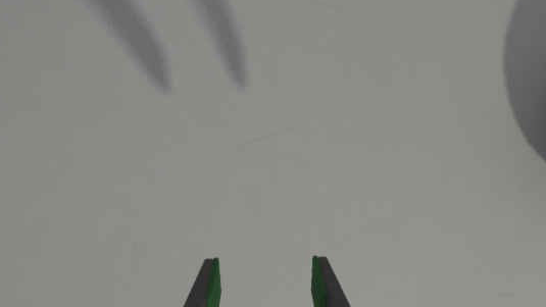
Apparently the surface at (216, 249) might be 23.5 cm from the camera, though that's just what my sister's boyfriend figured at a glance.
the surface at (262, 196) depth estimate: 17.8 cm
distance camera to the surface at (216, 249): 18.3 cm
